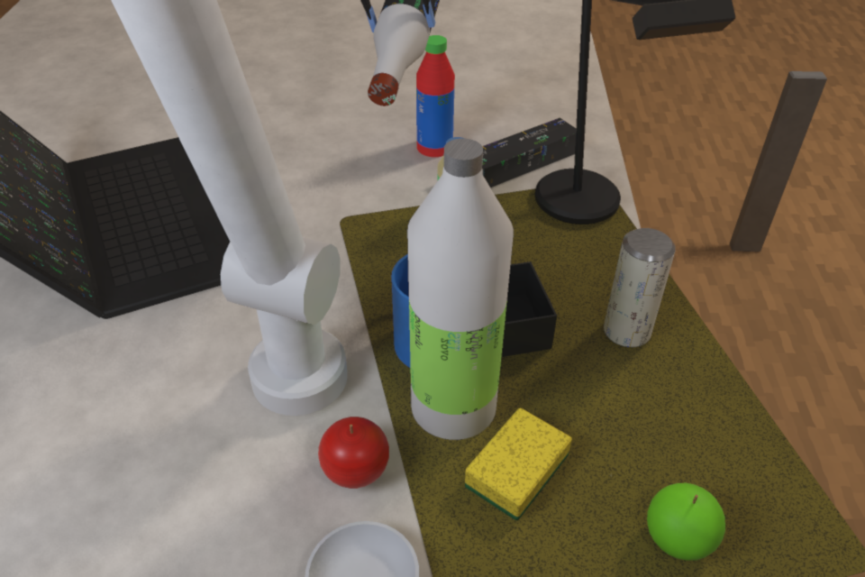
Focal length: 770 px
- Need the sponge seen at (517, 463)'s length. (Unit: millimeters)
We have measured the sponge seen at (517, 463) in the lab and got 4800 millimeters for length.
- I think there's been a mix-up: it looks like 96 millimeters, not 4800 millimeters.
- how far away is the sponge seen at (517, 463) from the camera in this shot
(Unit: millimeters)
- 715 millimeters
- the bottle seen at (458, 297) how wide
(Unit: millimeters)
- 84 millimeters
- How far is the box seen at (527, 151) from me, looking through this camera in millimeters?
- 1086 millimeters
